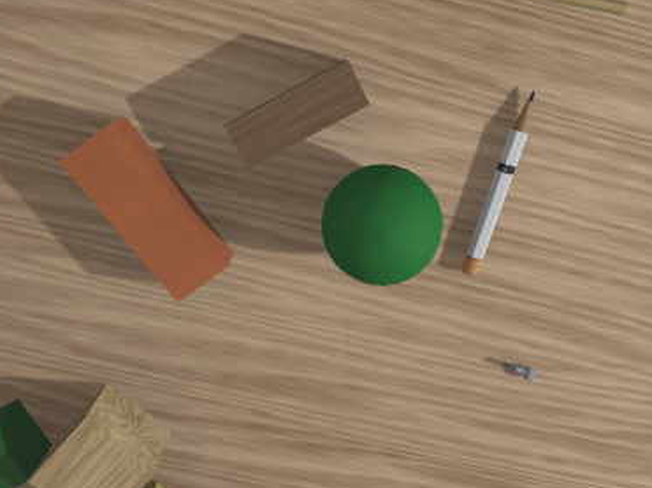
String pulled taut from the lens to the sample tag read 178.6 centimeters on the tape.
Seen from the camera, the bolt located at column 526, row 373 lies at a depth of 36.2 centimeters.
